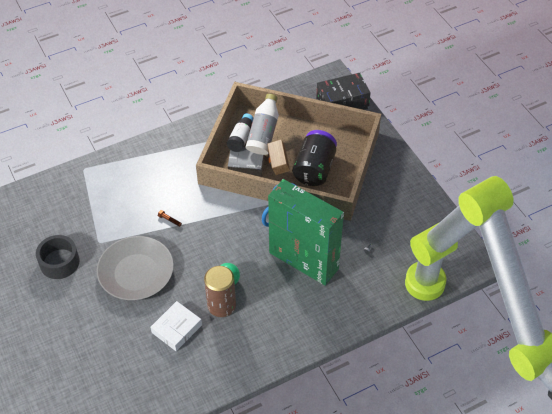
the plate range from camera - 224 cm
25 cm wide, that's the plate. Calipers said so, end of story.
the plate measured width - 25 cm
